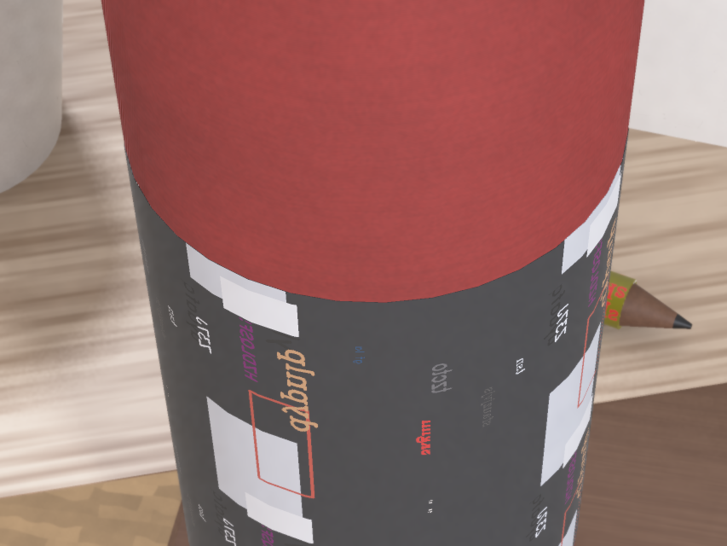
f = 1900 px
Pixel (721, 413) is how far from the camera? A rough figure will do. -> 43 cm
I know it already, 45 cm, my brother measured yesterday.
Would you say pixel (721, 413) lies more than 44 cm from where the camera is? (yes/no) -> Yes
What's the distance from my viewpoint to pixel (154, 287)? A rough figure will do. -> 31 cm
